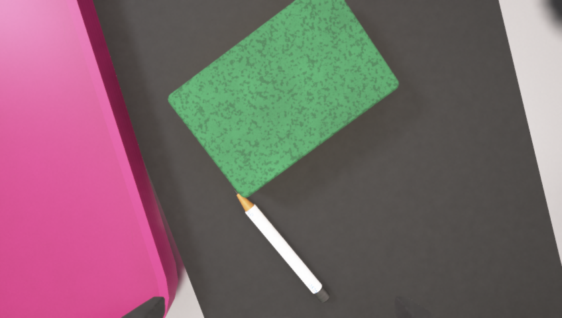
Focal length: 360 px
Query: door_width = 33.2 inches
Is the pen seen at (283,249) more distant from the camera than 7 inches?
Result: yes
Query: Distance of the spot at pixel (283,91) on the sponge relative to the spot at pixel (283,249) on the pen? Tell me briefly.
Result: Roughly 4 inches.
